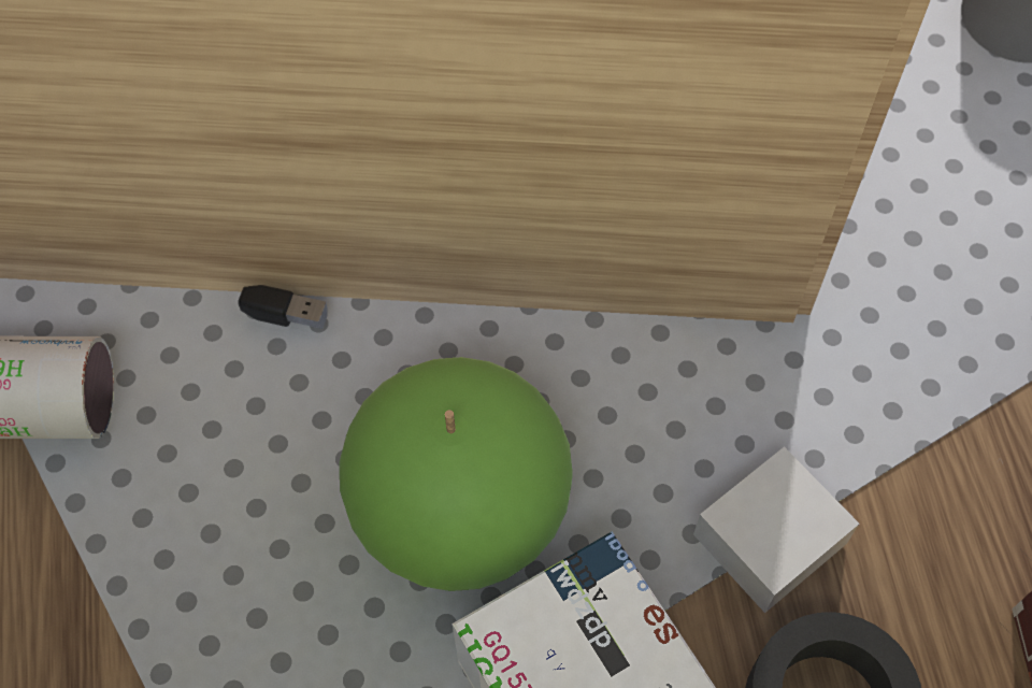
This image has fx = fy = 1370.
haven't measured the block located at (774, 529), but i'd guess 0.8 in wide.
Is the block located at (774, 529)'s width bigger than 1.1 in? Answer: yes
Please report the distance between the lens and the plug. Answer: 18.2 in
